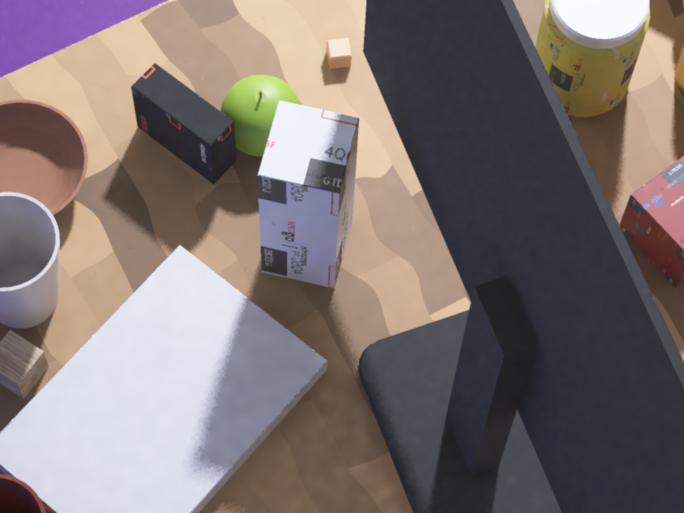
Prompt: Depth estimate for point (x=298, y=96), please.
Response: about 1703 millimeters

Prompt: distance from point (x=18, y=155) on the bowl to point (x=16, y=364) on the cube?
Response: about 211 millimeters

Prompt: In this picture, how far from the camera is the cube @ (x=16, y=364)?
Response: about 1555 millimeters

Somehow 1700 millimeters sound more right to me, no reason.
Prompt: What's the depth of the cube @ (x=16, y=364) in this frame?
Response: about 1555 millimeters

